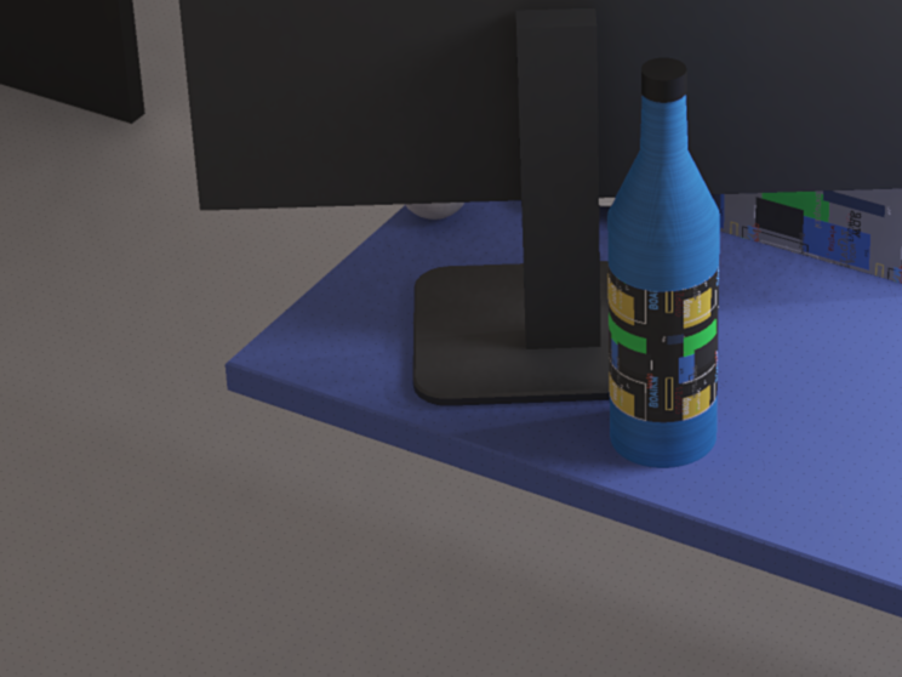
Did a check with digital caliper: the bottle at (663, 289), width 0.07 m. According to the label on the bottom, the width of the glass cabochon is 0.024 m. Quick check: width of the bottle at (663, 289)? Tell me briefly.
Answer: 0.07 m wide.
